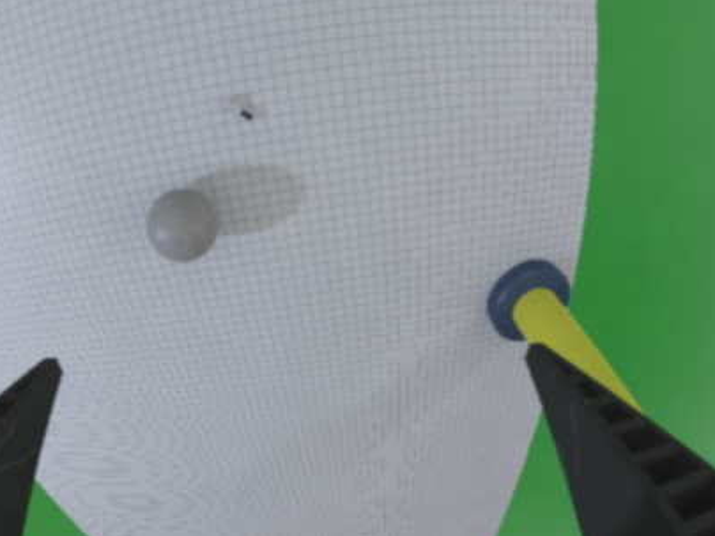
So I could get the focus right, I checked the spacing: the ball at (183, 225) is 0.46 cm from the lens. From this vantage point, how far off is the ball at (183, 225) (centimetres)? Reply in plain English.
That 0.46 cm doesn't fit this picture. I'd estimate 30.9 cm.

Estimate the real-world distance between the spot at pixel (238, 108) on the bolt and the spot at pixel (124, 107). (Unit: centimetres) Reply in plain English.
I'd say 8.9 cm.

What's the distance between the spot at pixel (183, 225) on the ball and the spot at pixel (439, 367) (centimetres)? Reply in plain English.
Just about 31.2 cm.

